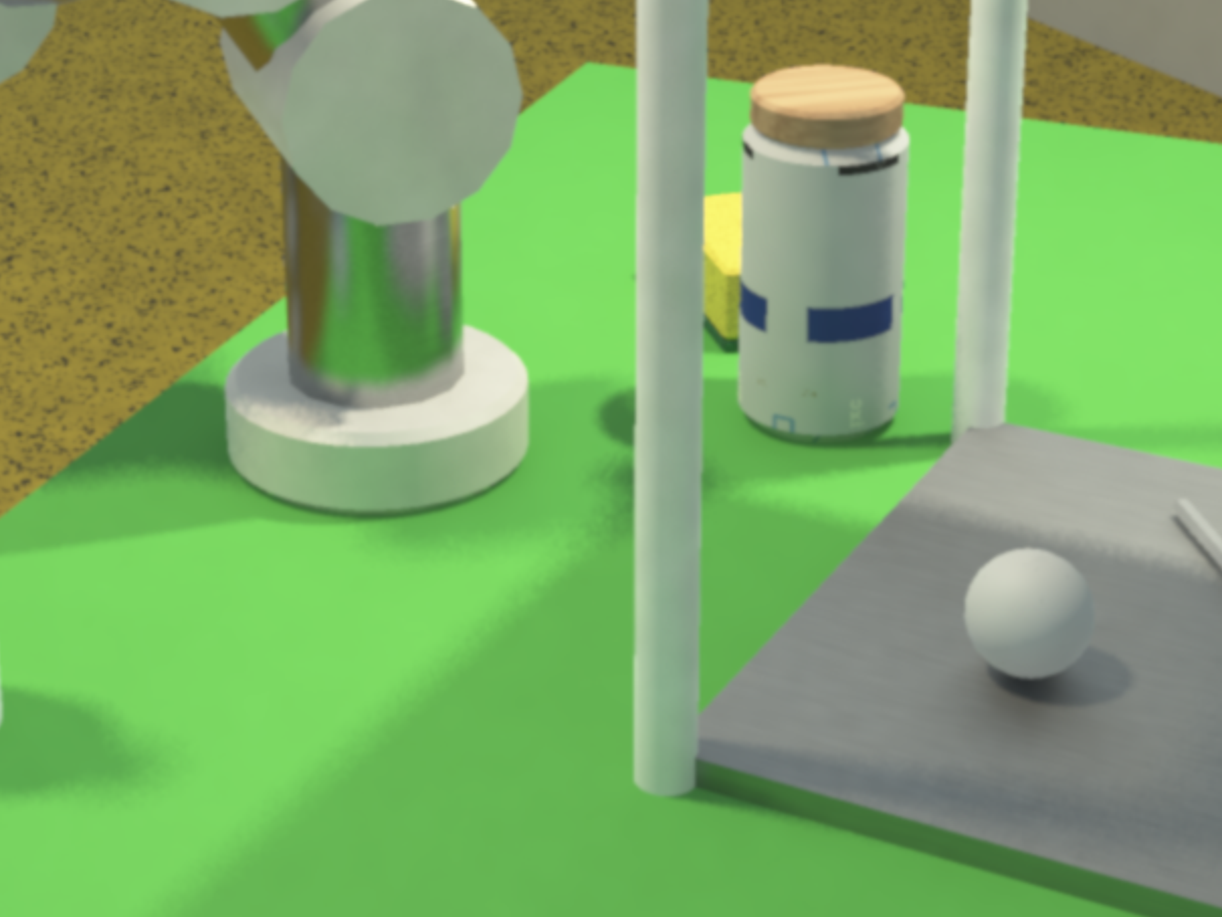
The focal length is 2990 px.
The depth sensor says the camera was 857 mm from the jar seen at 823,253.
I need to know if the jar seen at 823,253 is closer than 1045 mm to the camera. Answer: yes
